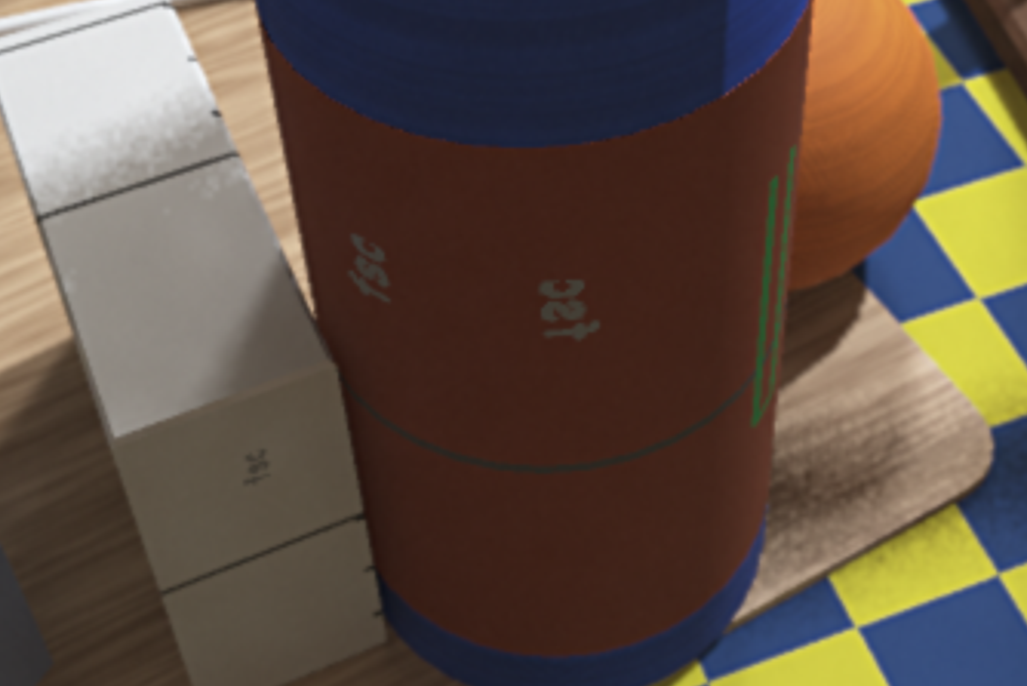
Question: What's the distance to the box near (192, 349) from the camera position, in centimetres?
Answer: 24.1

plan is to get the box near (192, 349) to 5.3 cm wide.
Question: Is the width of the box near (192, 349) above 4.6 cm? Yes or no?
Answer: No.

